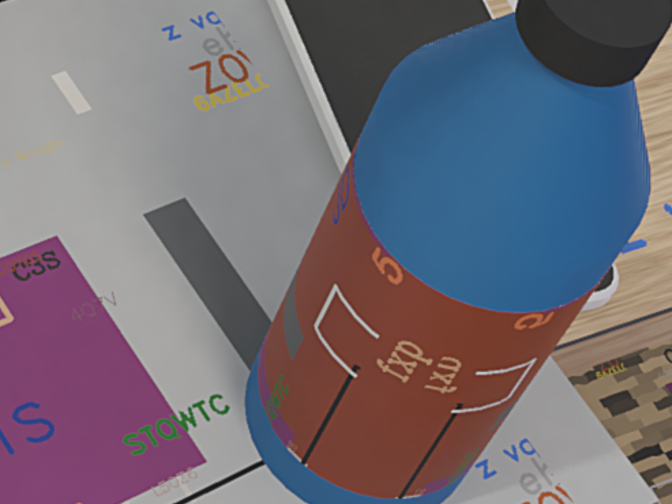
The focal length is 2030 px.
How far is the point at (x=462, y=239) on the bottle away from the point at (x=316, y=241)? Straight line: 63 millimeters.
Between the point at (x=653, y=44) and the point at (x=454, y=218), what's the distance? It's about 58 millimeters.
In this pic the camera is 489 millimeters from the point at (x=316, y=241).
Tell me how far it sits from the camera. Depth: 489 millimeters.
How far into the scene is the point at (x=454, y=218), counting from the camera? It's 434 millimeters away.
